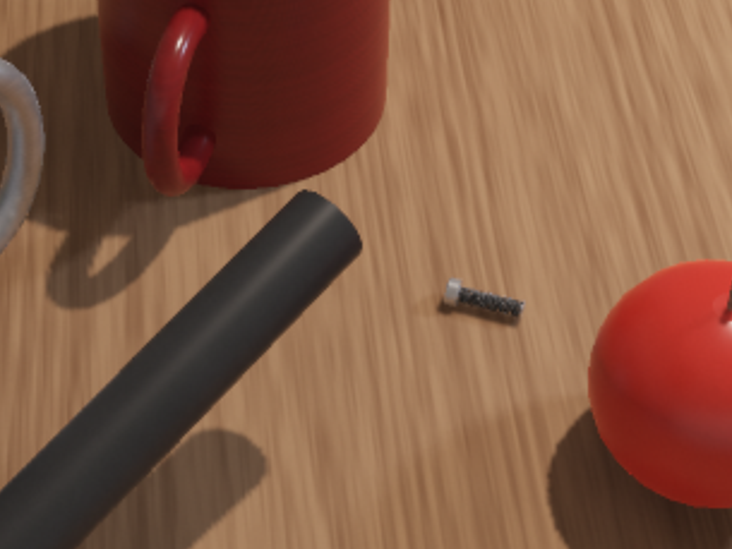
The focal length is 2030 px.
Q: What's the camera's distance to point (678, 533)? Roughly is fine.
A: about 53 cm
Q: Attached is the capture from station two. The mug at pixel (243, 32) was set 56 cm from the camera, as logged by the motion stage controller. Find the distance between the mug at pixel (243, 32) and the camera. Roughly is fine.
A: 56 cm
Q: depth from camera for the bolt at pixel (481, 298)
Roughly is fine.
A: about 57 cm
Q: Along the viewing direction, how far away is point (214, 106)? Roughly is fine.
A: about 58 cm
